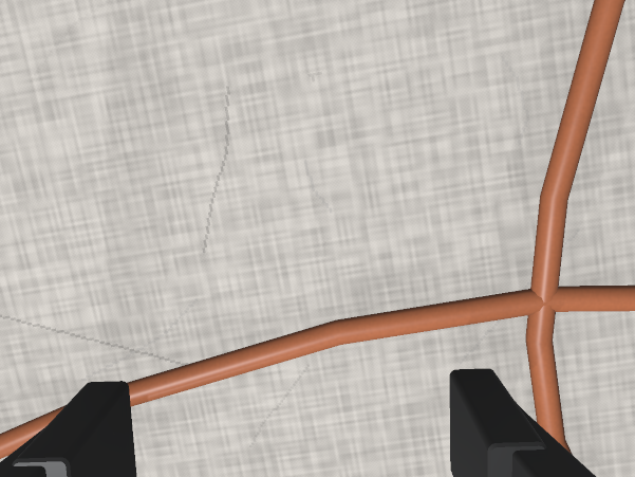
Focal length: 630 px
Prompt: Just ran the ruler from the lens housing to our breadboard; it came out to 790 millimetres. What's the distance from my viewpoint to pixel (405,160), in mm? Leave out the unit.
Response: 134

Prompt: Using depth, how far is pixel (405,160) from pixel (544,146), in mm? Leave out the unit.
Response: 29

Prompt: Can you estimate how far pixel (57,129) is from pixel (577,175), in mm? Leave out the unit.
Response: 111

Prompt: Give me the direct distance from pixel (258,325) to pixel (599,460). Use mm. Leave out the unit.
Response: 83

